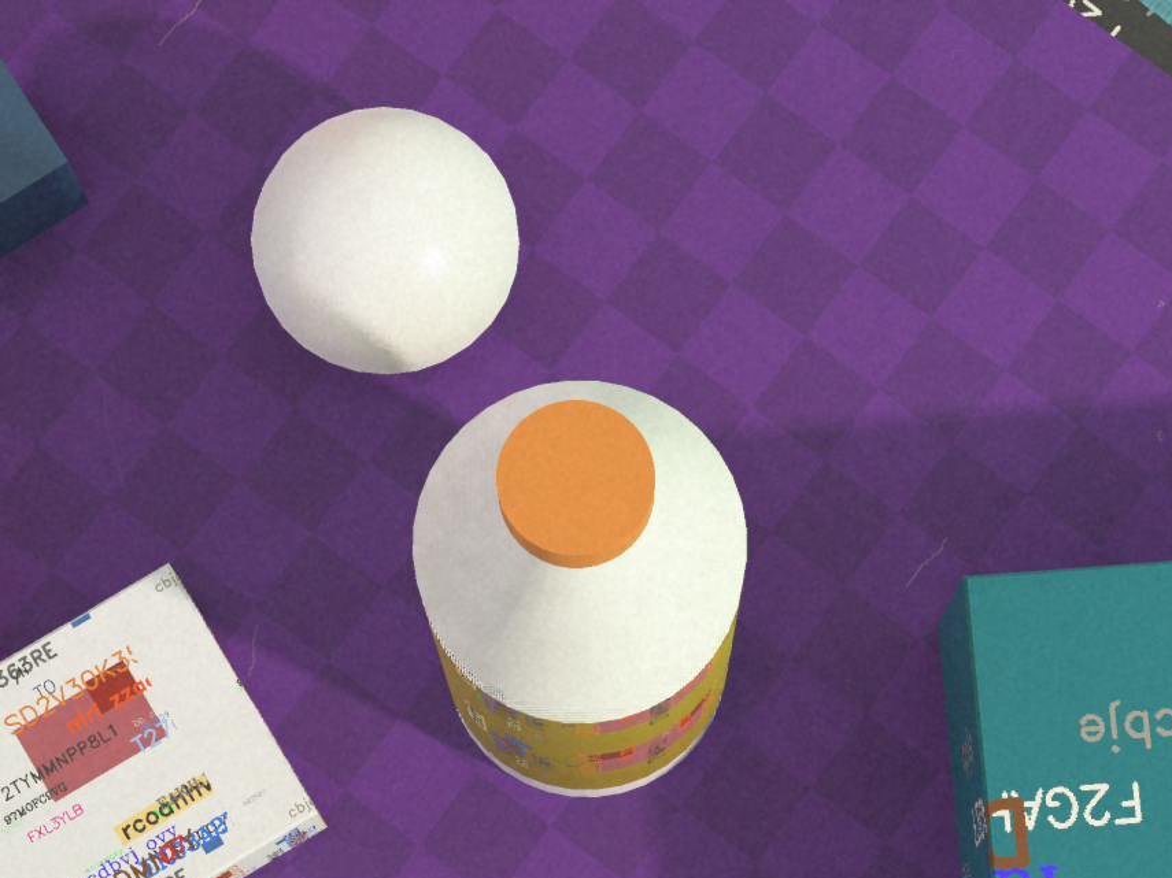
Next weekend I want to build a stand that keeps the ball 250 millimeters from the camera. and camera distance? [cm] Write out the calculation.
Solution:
True size ≈ 6.3 cm
Edges: (291, 147), (479, 335)
Size in the image = √((479 - 291)² + (335 - 147)²) = 266 px
Focal length ≈ 3660 px
Distance = focal length × true size / size in the image = 3660 × 6.3 / 266 = 86.7 cm
